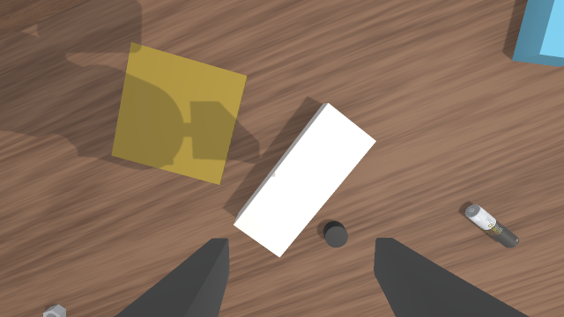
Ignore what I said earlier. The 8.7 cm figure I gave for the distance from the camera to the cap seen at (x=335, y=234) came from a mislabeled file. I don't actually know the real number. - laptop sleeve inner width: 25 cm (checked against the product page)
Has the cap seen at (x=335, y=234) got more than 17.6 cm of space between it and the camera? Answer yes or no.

Yes.

